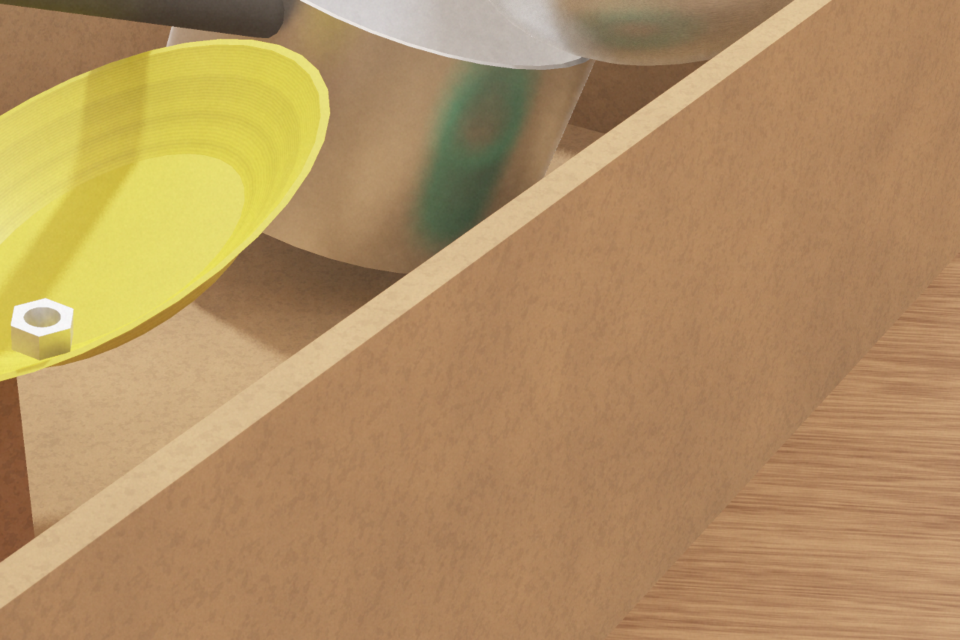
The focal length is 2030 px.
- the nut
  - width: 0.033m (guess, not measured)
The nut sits 0.559m from the camera.
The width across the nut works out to 0.017m.
